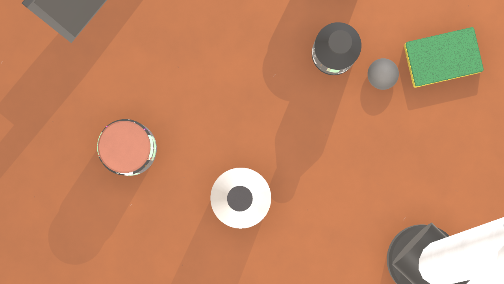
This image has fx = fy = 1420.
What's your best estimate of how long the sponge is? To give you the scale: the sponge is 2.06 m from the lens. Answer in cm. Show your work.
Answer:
Distance from the camera ≈ 206.0 cm, as given
Edges: (408, 65), (478, 49)
Size in the image = √((478 − 408)² + (65 − 49)²) = 72 px
Actual size = distance from the camera × size in the image / focal length = 206.0 × 72 / 1420 = 10.4 cm
